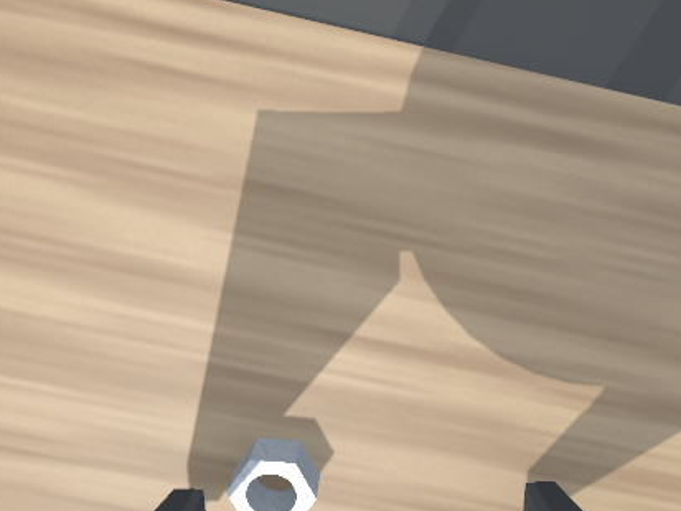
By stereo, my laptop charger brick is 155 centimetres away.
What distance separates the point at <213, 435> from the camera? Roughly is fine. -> 12 centimetres
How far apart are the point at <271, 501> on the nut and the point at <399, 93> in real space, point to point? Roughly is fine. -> 9 centimetres
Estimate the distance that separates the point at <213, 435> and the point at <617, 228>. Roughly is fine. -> 9 centimetres
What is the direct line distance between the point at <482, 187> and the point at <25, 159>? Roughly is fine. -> 9 centimetres
